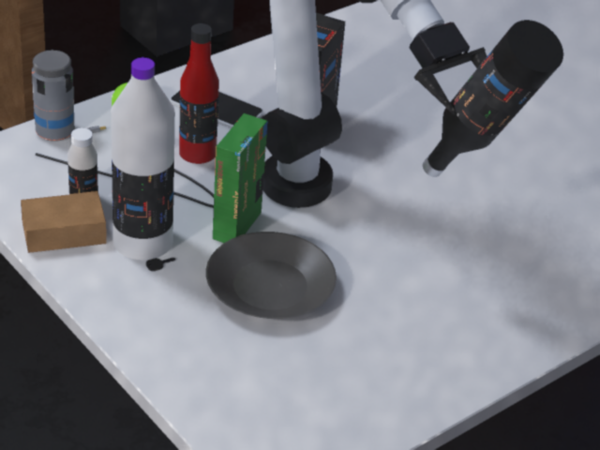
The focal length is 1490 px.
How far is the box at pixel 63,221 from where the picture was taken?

Approximately 215cm

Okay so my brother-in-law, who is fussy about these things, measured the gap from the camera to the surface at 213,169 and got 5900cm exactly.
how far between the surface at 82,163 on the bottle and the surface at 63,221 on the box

Approximately 10cm

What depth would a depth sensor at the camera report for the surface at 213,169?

It looks closer to 234cm, so I'd double-check that 5900cm.

